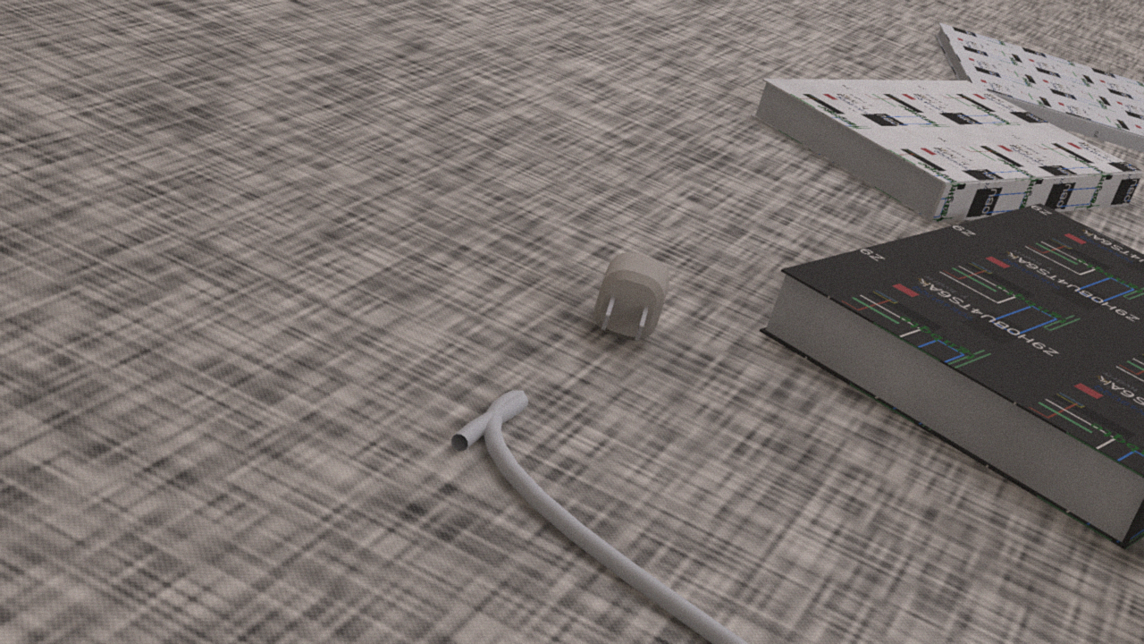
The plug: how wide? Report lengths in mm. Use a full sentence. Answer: The plug has a width of 24 millimetres.
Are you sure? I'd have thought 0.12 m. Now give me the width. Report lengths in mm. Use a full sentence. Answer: Width-wise, the plug comes in at 24 millimetres.
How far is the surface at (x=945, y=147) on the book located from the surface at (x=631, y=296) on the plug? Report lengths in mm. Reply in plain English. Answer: Straight-line distance, the surface at (x=945, y=147) on the book to the surface at (x=631, y=296) on the plug: 348 millimetres.
